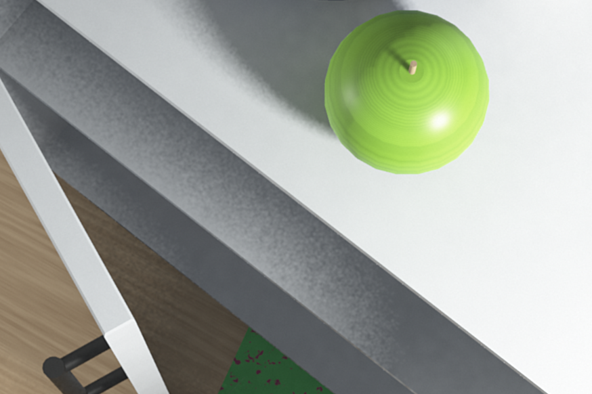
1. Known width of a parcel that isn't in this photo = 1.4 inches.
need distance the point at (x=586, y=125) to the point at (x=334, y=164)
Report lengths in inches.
Somewhere around 4.2 inches.
